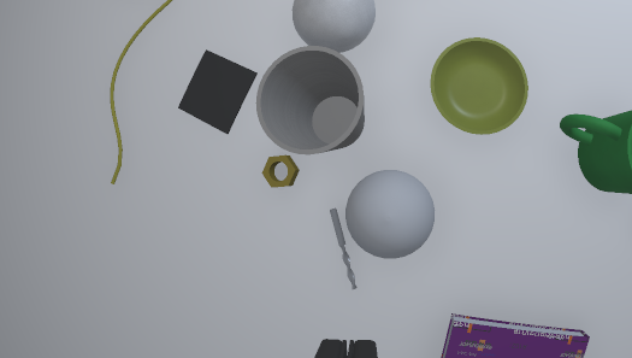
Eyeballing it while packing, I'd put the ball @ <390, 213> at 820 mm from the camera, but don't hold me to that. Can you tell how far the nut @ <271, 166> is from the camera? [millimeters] Maybe 344 mm.
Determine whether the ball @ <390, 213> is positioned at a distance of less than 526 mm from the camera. yep
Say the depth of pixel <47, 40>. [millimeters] 423 mm or so.
